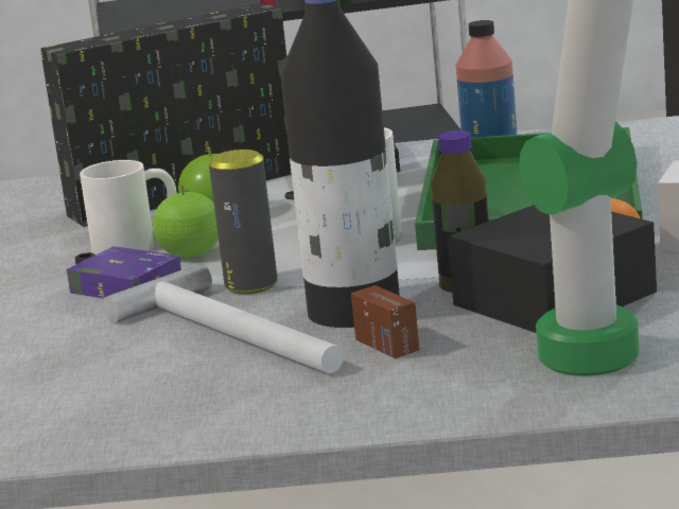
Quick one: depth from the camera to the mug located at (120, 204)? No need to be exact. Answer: Roughly 1.9 metres from the viewpoint.
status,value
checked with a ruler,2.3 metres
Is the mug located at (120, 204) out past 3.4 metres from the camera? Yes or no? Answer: no
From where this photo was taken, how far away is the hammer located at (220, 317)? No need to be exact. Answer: The camera is 2 metres from the hammer located at (220, 317).
